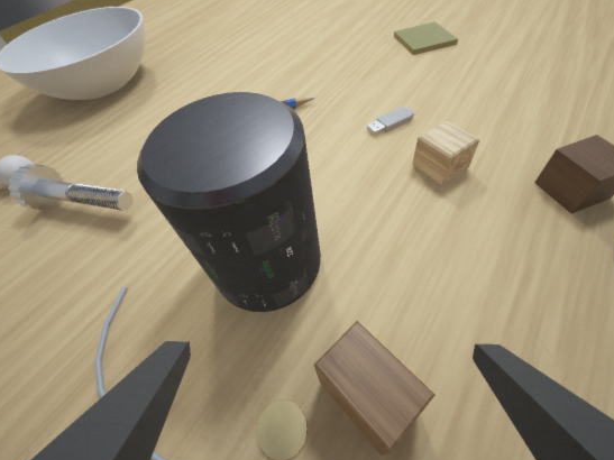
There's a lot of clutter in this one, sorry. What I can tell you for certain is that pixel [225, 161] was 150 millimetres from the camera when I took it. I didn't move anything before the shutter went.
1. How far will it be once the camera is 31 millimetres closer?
119 millimetres
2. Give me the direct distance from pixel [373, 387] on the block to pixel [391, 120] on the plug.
~278 millimetres
